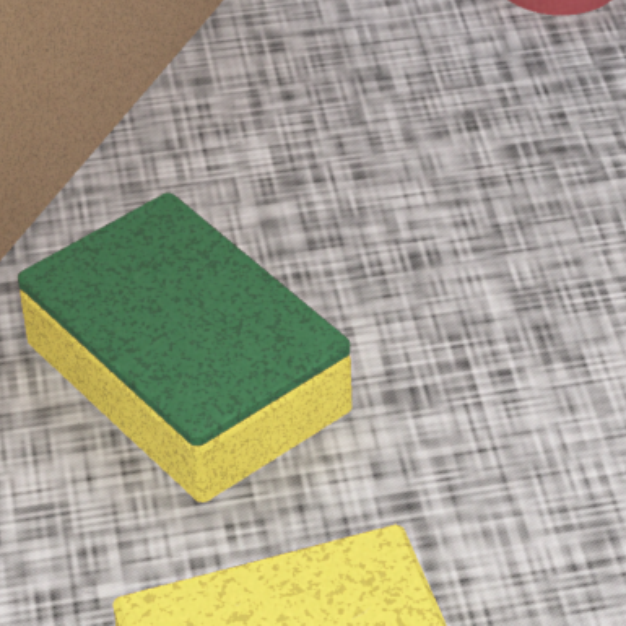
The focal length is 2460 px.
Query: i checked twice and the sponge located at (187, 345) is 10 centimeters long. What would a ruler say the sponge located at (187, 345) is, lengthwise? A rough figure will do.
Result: 10 centimeters
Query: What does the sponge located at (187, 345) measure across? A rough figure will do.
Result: 7 centimeters
